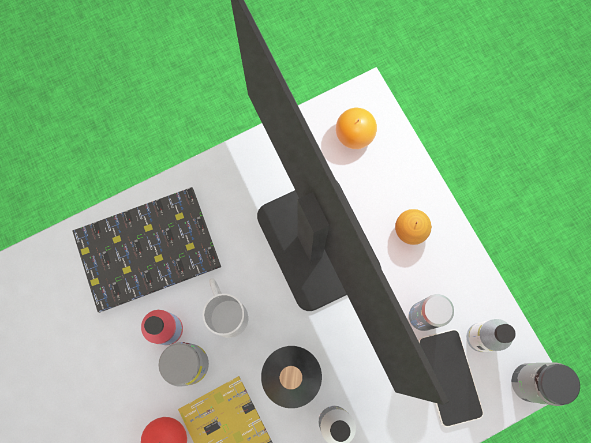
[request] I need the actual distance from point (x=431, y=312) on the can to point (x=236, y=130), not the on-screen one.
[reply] The vector from point (x=431, y=312) on the can to point (x=236, y=130) has a length of 41.4 inches.
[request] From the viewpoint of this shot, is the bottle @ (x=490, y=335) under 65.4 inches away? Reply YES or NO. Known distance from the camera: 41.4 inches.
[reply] YES
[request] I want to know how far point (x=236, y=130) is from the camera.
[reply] Relative to the camera, point (x=236, y=130) sits at a depth of 75.8 inches.
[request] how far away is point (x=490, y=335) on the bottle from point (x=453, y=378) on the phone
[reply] The vector from point (x=453, y=378) on the phone to point (x=490, y=335) on the bottle has a length of 5.4 inches.
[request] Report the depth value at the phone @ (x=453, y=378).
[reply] The scene depth at the phone @ (x=453, y=378) is 45.1 inches.
